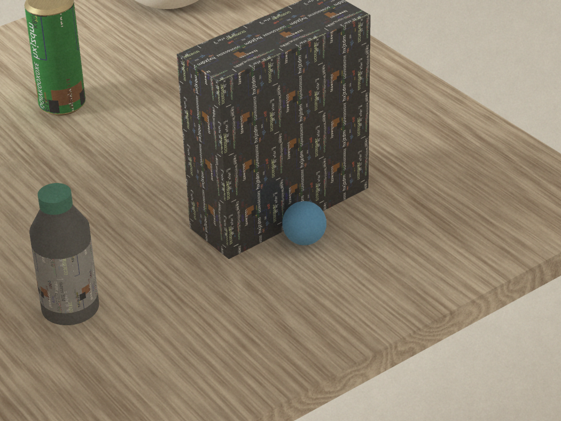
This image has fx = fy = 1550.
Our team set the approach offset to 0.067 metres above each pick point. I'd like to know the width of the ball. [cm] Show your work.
Depth ≈ 148.6 cm
Edge pixels: (282, 223), (326, 223)
Size in the image = 326 − 282 = 44 px
True size = depth × size in the image ÷ focal length = 148.6 × 44 ÷ 1550 = 4.2 cm
